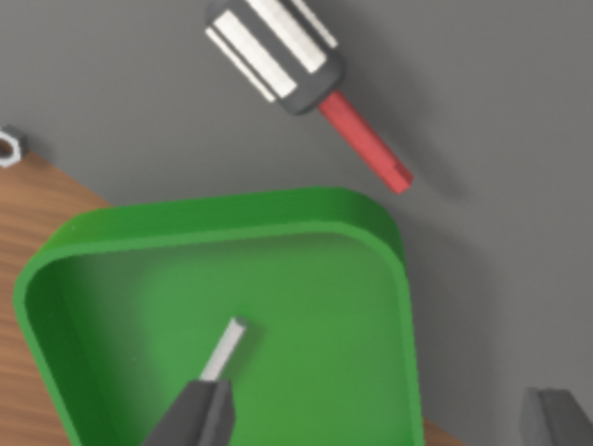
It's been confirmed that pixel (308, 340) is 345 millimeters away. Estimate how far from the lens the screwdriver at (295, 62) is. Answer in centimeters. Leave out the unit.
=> 23.6
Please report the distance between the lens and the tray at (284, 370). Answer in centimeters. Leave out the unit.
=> 35.7
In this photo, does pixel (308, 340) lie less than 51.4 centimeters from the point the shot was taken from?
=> yes
